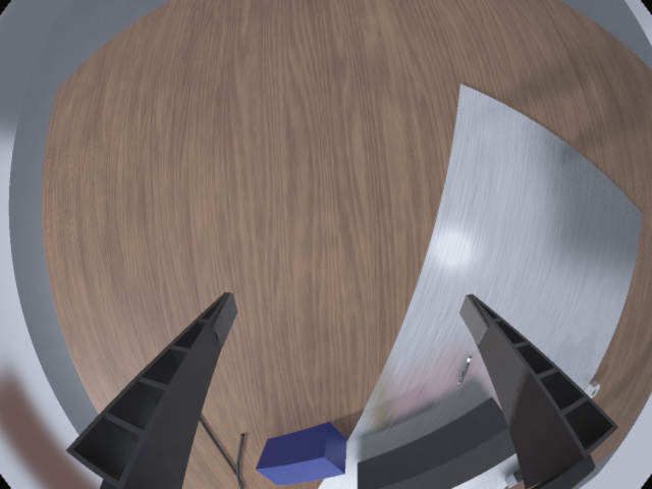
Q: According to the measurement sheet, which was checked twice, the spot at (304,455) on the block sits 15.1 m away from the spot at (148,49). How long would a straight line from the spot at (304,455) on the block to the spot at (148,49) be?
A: Roughly 15.1 inches. The 15.1 m figure must have the wrong number or unit.
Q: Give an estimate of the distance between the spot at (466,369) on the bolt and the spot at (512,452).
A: About 4.2 inches
